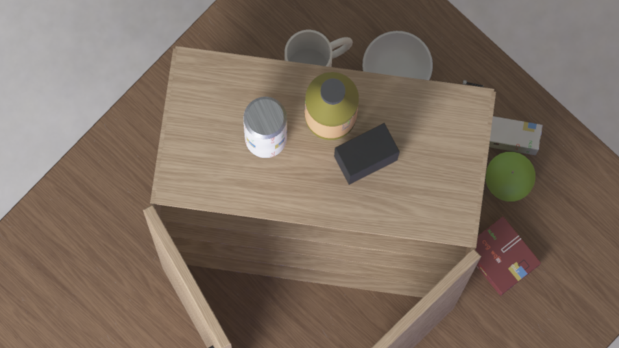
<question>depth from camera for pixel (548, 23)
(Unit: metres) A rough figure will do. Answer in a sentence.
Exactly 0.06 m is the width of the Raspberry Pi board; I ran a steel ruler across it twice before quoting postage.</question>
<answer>Seen from the camera, pixel (548, 23) lies at a depth of 4.8 m.</answer>
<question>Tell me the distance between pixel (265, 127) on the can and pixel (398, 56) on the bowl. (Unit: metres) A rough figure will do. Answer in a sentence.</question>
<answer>The vector from pixel (265, 127) on the can to pixel (398, 56) on the bowl has a length of 0.7 m.</answer>
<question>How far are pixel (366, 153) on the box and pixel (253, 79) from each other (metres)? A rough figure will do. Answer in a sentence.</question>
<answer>The Euclidean distance from pixel (366, 153) on the box to pixel (253, 79) measures 0.2 m.</answer>
